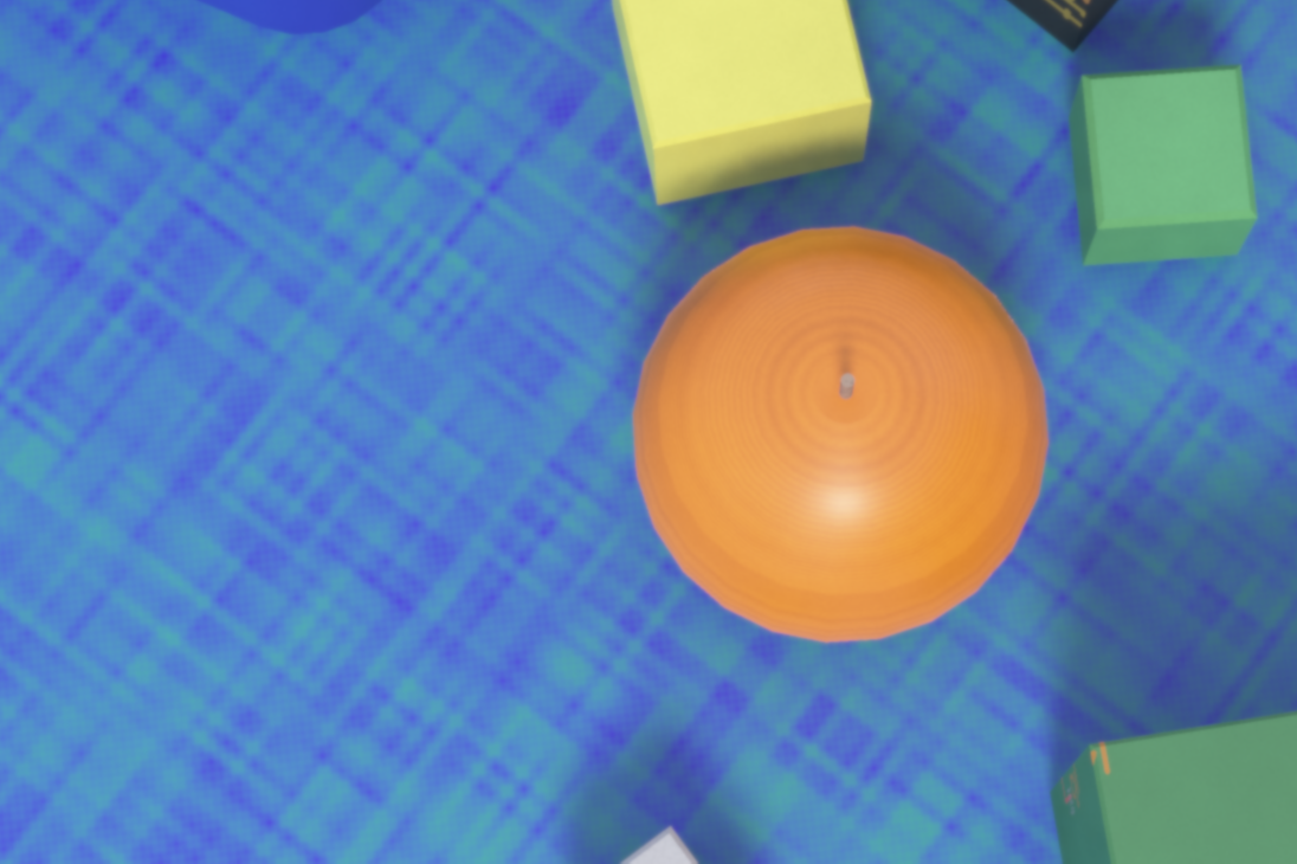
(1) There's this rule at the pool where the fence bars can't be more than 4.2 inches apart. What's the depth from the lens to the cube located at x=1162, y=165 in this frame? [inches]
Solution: Around 27.6 inches
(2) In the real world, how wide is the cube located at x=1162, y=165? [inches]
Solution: Around 1.4 inches
